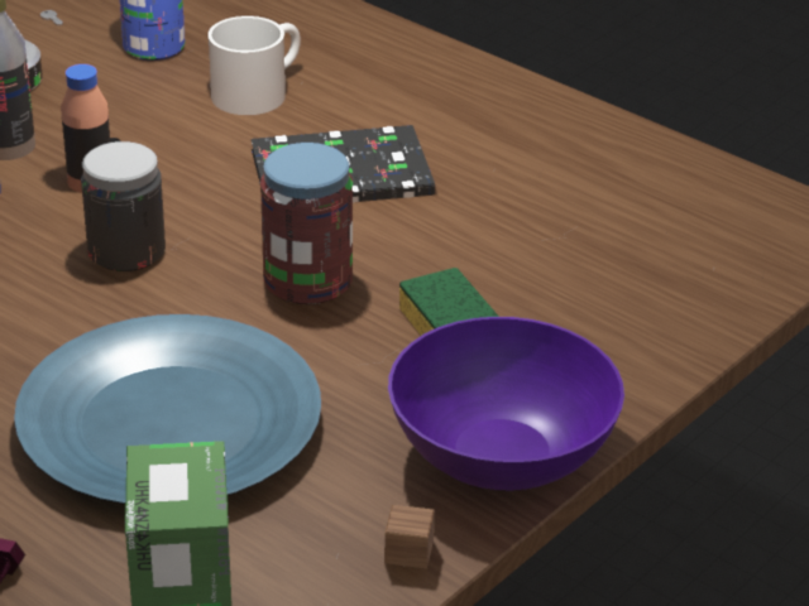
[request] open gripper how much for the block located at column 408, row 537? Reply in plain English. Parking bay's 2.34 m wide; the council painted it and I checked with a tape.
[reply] The span of the block located at column 408, row 537 from edge to edge is 0.04 m.
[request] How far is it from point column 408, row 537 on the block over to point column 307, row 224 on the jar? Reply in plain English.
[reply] The straight-line distance between point column 408, row 537 on the block and point column 307, row 224 on the jar is 0.37 m.
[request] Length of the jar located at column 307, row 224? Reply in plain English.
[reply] The true length of the jar located at column 307, row 224, not its pixel size, is 0.15 m.
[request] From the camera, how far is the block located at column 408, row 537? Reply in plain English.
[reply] In camera coordinates, the block located at column 408, row 537 has a depth of 1.6 m.
